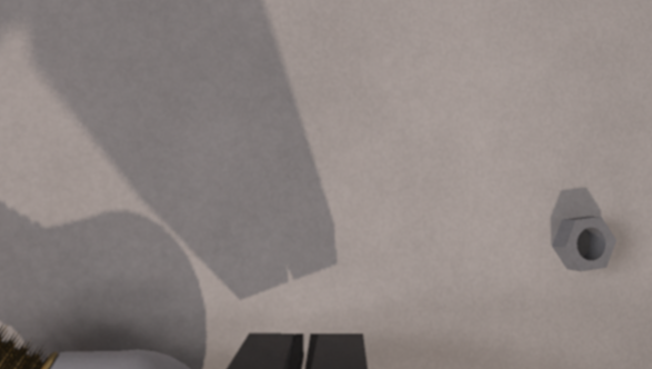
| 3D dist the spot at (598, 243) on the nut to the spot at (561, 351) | 22 mm |
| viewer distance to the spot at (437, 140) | 139 mm |
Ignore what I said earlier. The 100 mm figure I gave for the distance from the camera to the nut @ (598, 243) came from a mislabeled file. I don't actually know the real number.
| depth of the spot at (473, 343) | 140 mm |
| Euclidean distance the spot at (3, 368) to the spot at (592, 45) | 116 mm |
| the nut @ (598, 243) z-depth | 144 mm |
